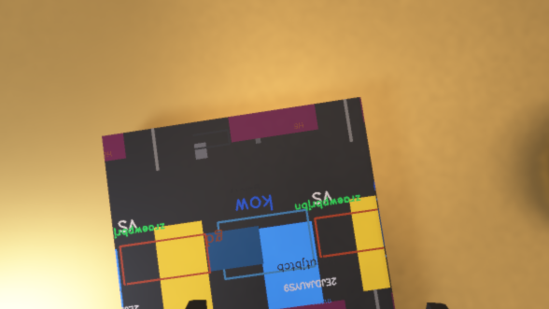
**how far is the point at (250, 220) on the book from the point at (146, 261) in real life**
6.5 cm.

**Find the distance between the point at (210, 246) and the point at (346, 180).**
8.7 cm.

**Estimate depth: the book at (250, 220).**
19.6 cm.

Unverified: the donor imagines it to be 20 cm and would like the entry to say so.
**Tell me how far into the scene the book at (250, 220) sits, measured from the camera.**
19.6 cm.

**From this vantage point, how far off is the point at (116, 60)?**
22.7 cm.

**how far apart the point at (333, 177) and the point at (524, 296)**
13.9 cm.

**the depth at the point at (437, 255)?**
20.8 cm.

